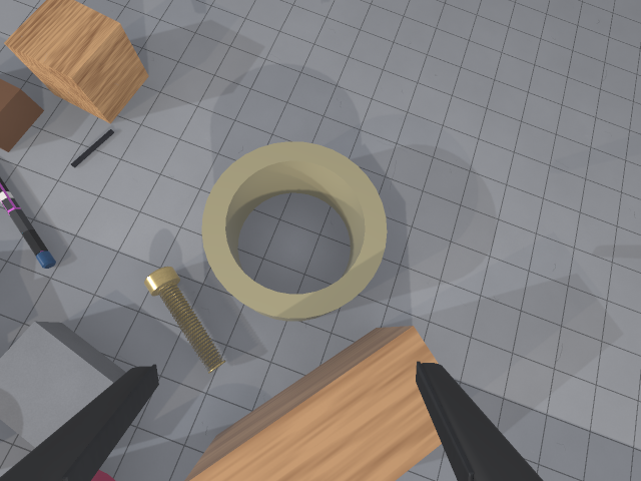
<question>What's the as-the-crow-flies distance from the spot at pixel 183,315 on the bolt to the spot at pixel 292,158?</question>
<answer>0.112 m.</answer>
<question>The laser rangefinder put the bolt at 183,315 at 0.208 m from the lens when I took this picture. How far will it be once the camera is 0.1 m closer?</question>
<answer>0.108 m.</answer>
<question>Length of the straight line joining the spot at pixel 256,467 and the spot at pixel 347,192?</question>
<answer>0.144 m.</answer>
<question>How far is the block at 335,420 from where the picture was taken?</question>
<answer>0.147 m.</answer>
